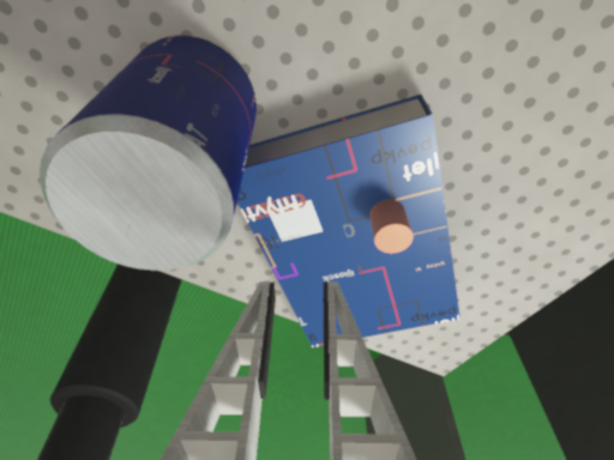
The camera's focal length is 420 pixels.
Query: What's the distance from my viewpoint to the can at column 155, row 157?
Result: Approx. 148mm
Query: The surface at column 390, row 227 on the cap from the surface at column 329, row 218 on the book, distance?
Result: Approx. 44mm
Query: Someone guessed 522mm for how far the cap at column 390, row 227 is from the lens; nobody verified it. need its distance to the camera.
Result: Approx. 240mm
